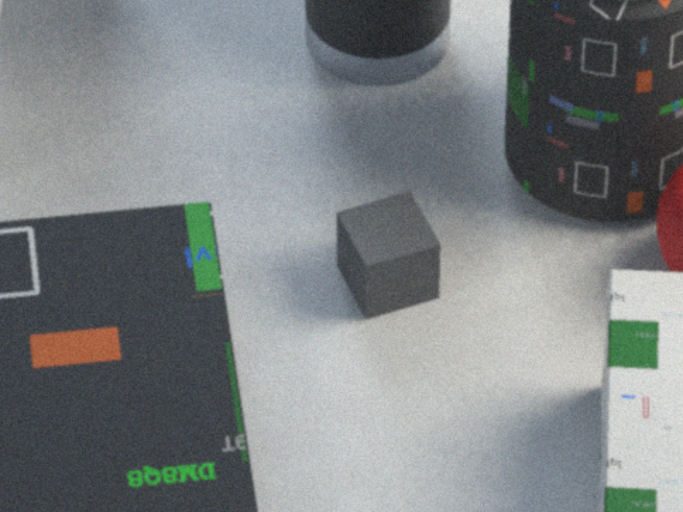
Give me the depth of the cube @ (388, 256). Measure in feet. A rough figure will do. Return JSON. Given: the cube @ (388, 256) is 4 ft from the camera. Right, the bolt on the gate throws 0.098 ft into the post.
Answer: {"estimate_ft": 4}
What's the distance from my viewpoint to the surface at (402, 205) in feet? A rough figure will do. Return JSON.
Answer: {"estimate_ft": 4}
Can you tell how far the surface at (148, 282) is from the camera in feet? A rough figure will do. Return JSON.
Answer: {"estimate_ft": 4}
